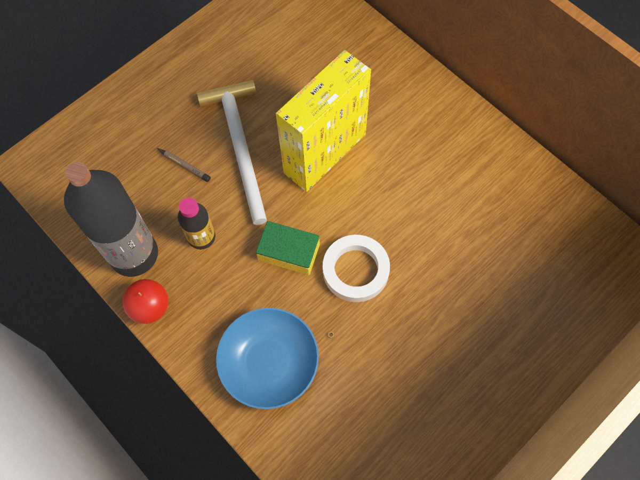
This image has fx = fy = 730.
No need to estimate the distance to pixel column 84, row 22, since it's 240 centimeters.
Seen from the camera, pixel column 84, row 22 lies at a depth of 240 centimeters.
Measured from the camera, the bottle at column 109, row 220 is 102 centimeters away.
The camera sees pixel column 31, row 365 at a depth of 164 centimeters.
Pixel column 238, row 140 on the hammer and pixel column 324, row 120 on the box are 22 centimeters apart.
